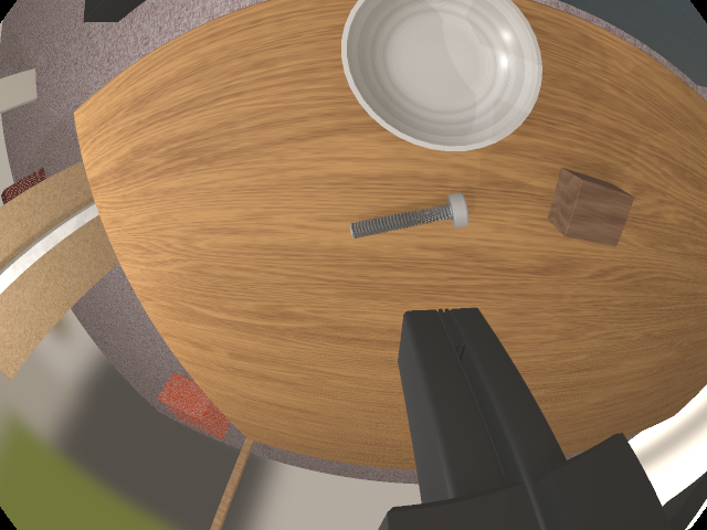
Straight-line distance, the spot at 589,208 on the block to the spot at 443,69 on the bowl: 0.13 metres.
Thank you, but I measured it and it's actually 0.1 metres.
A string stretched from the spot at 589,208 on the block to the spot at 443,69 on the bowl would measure 0.1 metres.
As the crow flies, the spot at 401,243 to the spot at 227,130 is 0.12 metres.
